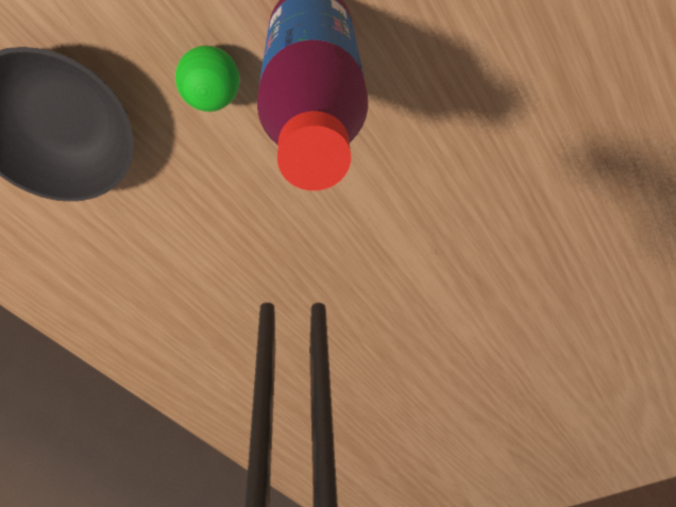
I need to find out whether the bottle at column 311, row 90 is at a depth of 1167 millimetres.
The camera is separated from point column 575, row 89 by 386 millimetres.
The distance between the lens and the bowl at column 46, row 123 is 374 millimetres.
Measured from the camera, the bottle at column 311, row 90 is 236 millimetres away.
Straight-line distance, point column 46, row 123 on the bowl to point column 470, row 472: 605 millimetres.
